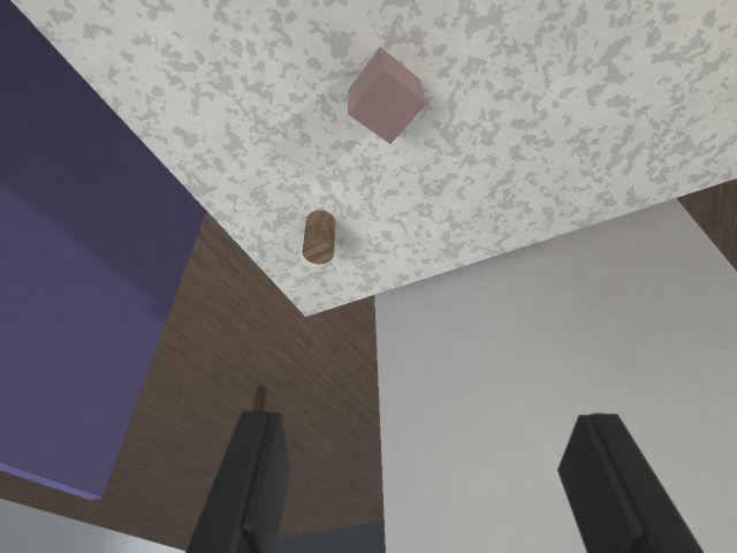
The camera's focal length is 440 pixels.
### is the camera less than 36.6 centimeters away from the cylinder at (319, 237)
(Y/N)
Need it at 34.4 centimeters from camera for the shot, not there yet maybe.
N

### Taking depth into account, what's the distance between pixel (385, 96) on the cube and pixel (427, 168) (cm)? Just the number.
11.1

